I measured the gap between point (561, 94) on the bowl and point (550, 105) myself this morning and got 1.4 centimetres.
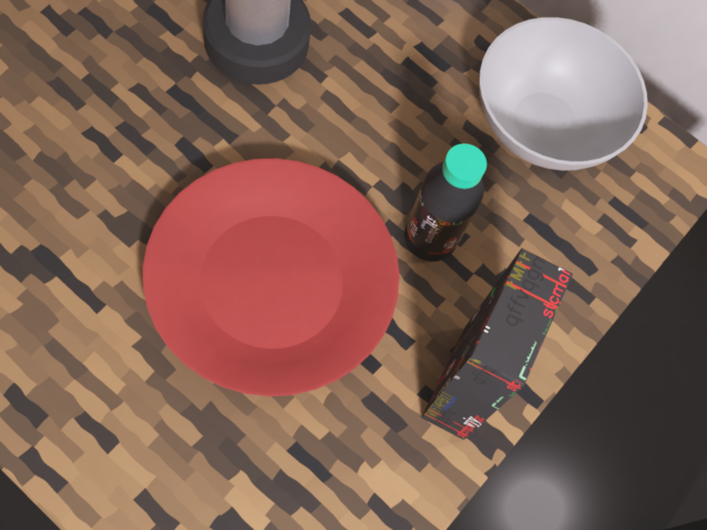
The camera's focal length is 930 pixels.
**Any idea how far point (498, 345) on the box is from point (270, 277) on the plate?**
20.3 centimetres.

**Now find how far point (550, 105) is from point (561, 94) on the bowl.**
1.4 centimetres.

